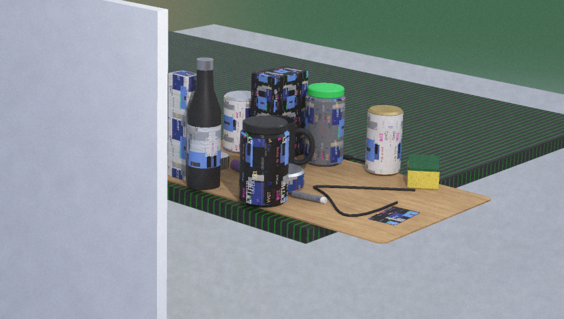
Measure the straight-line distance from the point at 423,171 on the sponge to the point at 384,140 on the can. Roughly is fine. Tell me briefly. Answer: About 0.1 m.
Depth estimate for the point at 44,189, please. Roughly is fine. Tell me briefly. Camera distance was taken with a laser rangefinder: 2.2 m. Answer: That's 2.2 m.
